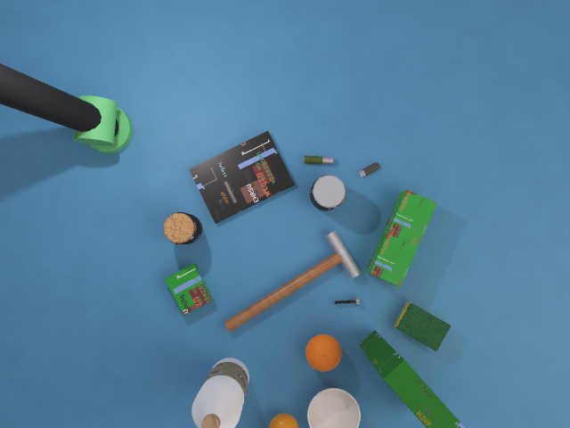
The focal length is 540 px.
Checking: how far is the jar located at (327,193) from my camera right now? Approximately 44.2 in
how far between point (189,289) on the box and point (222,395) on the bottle Approximately 11.6 in
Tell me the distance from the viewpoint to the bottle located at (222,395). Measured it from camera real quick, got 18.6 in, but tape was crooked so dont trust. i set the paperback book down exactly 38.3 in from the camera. Approximately 37.4 in
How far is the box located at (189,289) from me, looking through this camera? Approximately 46.5 in
